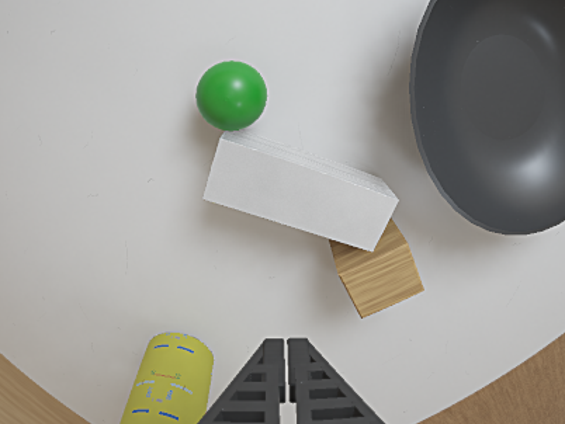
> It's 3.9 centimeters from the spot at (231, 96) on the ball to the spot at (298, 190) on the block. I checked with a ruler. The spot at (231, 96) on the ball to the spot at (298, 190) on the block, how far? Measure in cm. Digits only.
3.9
